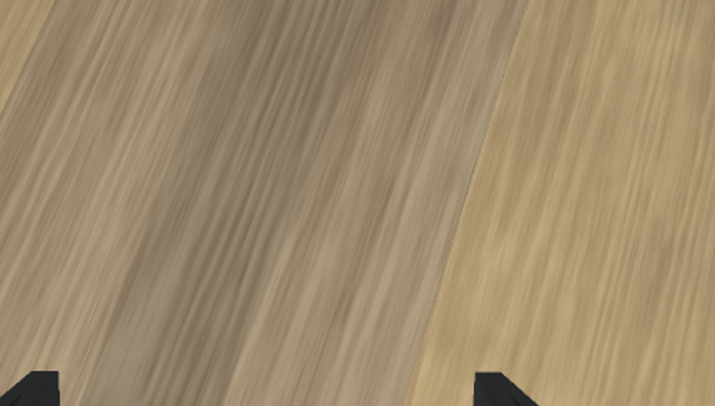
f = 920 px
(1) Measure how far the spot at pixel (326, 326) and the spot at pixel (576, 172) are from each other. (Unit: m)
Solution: Close to 0.119 meters.
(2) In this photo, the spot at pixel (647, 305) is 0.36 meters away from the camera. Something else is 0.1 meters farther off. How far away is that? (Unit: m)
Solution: That would be 0.46 meters.
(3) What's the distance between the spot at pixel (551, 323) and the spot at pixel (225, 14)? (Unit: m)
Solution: I get 0.198 meters.
